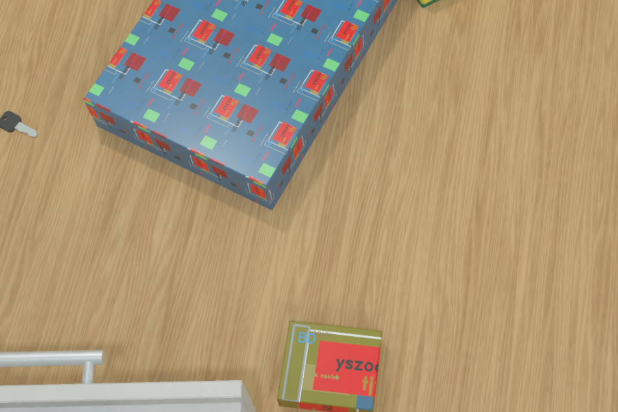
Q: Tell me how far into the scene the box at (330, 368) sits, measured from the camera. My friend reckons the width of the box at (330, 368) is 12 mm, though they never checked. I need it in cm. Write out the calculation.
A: Actual size: about 8.0 cm
Opposite edges: (283, 363), (377, 374)
Size in pixels = sqrt((377 - 283)^2 + (374 - 363)^2) = 95 px
Focal length: about 1130 px
Depth = focal length * actual size / size in pixels = 1130 * 8.0 / 95 = 95.2 cm
